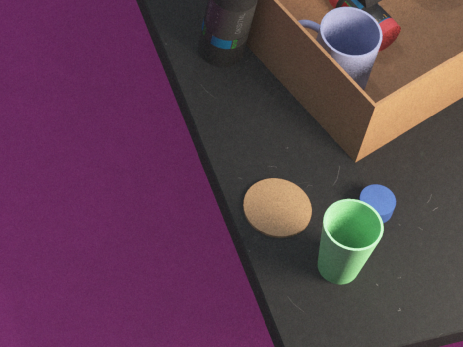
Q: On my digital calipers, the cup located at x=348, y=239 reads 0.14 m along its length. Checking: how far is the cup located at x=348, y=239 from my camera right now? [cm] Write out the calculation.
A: Real size: about 14.0 cm (given)
Endpoints: (345, 283), (356, 200)
Apparent size = sqrt((356 - 345)^2 + (283 - 200)^2) = 84 px
Focal length: about 2130 px
Depth = focal length * real size / apparent size = 2130 * 14.0 / 84 = 355.0 cm
